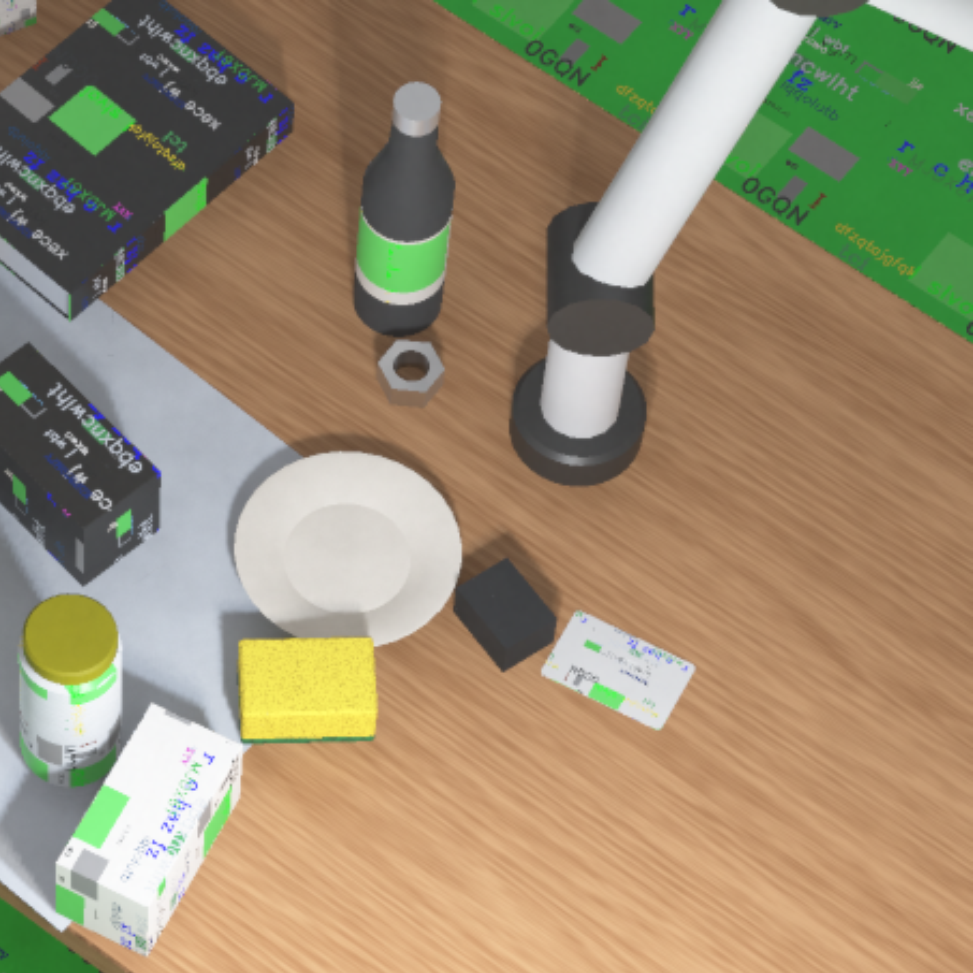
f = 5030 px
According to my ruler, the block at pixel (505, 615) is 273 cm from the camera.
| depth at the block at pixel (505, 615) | 273 cm |
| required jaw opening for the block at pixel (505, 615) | 5 cm |
